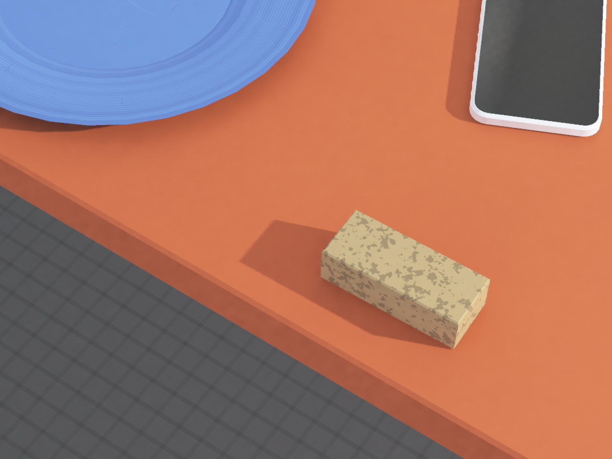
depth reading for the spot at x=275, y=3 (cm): 76.6
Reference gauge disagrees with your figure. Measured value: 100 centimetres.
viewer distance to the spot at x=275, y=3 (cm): 100
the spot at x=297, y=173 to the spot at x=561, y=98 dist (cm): 19.3
